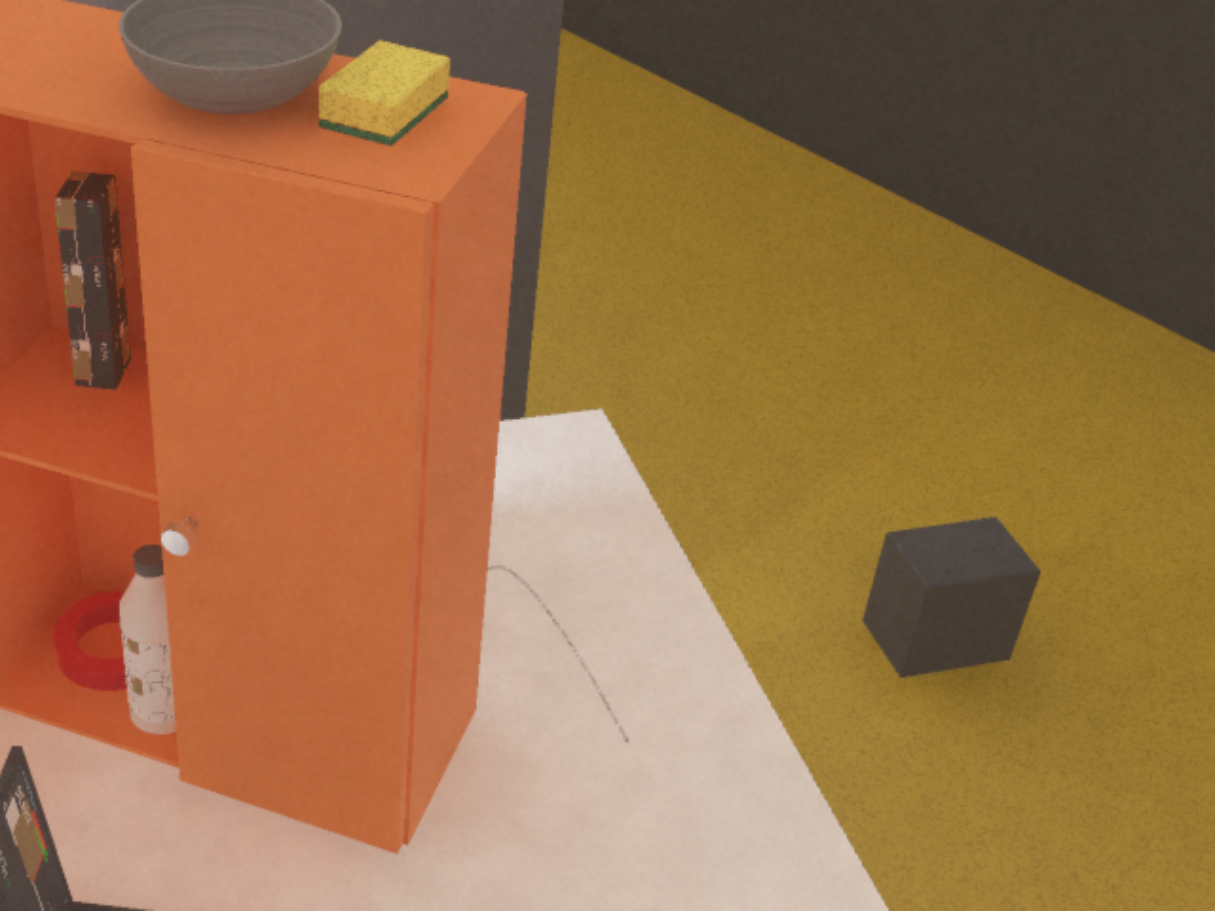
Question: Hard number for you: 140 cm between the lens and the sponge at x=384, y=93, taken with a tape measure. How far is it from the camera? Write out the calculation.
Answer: Depth ≈ 140.0 cm (as stated)
There's nothing to calculate: the depth is 140.0 cm.
